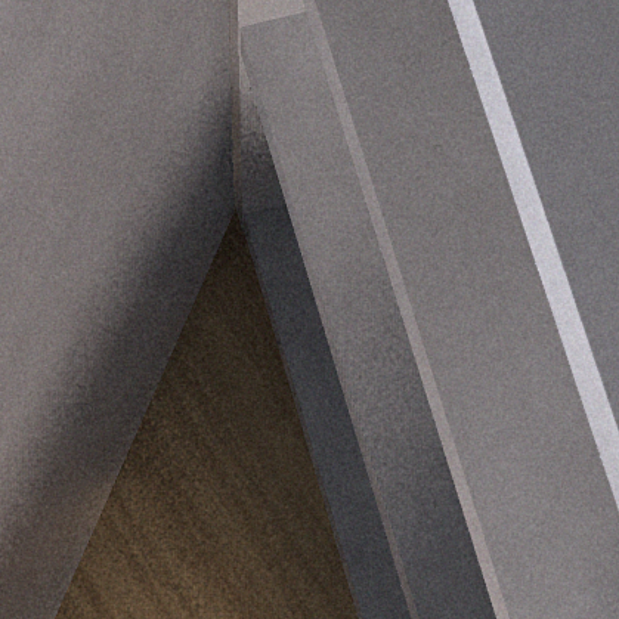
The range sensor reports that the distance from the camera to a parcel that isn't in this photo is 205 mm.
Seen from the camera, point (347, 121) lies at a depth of 530 mm.
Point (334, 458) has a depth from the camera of 803 mm.
